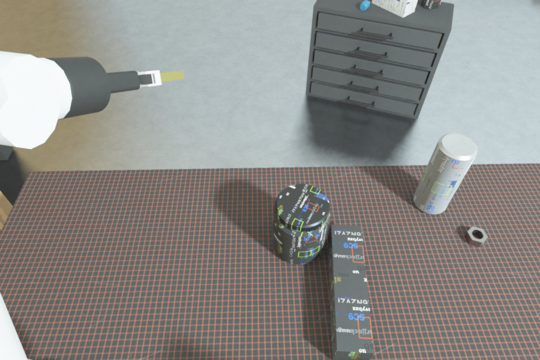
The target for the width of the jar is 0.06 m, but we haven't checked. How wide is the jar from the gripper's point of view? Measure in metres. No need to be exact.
Roughly 0.07 m.

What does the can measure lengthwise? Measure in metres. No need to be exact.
Roughly 0.14 m.

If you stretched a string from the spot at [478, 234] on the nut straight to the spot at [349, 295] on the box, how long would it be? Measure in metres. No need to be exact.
Roughly 0.25 m.

